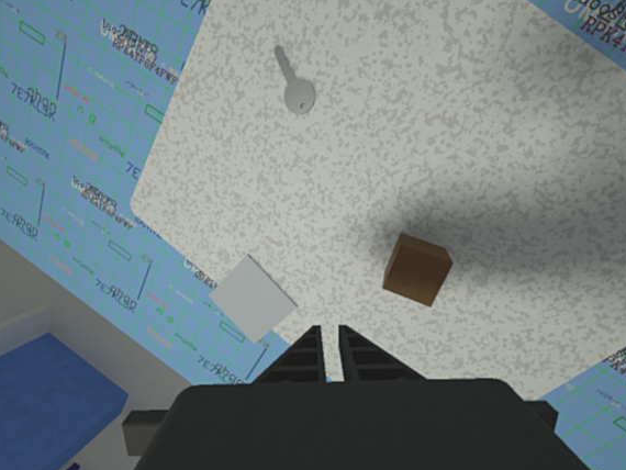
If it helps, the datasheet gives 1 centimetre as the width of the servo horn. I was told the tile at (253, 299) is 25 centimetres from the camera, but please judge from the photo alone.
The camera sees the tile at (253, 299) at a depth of 29 centimetres.
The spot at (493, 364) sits 24 centimetres from the camera.
